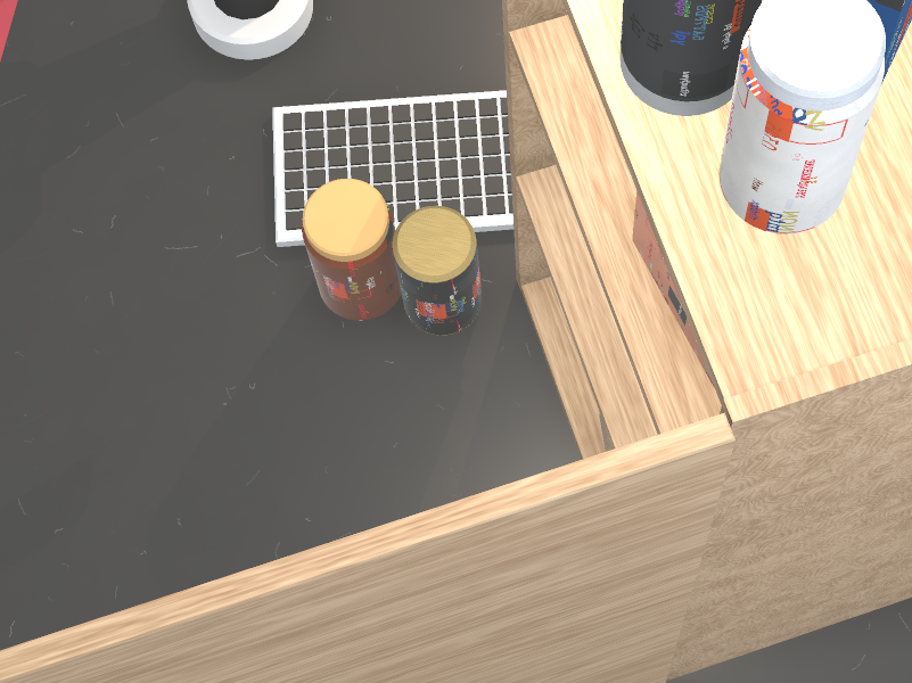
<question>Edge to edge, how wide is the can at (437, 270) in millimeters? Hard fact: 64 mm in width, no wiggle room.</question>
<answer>64 mm, as you mentioned.</answer>
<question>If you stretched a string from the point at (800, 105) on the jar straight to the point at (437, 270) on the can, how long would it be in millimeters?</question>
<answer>It comes to 703 mm.</answer>
